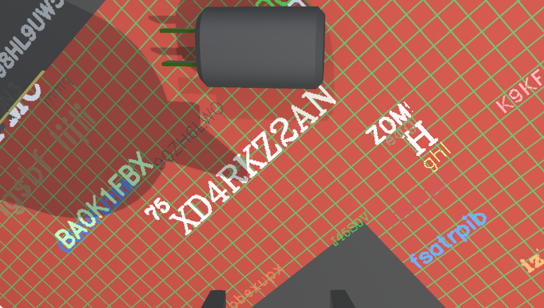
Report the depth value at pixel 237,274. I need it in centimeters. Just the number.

24.3

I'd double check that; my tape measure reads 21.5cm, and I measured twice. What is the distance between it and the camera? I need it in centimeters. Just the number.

21.5

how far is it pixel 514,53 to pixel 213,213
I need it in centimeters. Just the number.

12.6

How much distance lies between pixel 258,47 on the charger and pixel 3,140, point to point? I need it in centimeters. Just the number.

12

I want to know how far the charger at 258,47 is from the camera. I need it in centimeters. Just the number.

16.3

